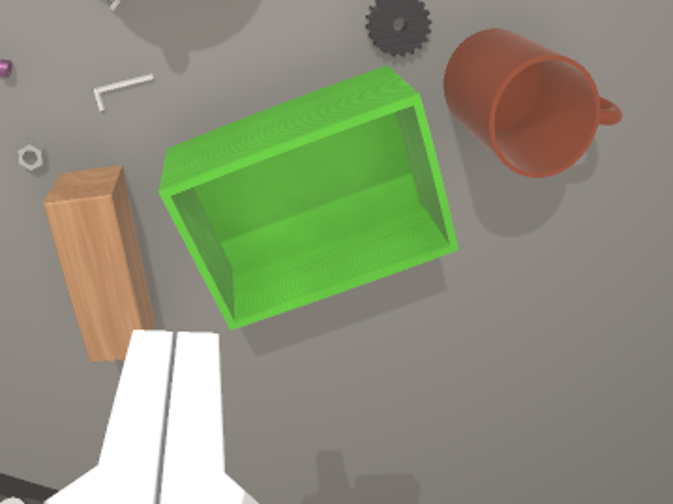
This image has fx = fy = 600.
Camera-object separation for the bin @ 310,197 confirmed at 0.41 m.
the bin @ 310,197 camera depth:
0.41 m
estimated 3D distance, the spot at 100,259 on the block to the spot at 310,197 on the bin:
0.146 m
